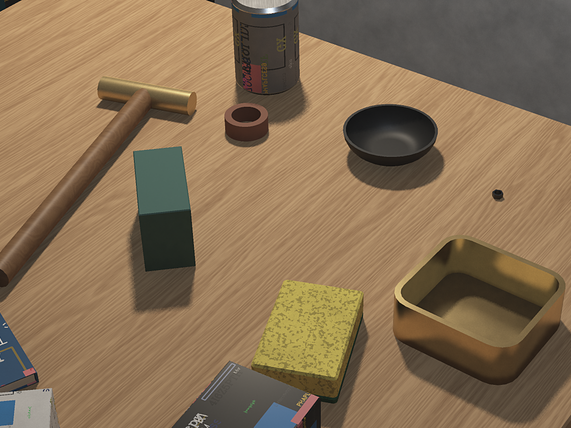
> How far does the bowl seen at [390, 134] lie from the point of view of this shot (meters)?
roughly 1.301 m
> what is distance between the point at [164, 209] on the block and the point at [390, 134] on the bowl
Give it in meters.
roughly 0.31 m
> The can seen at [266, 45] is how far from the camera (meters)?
roughly 1.332 m
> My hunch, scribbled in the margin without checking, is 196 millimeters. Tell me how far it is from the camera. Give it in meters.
roughly 1.332 m
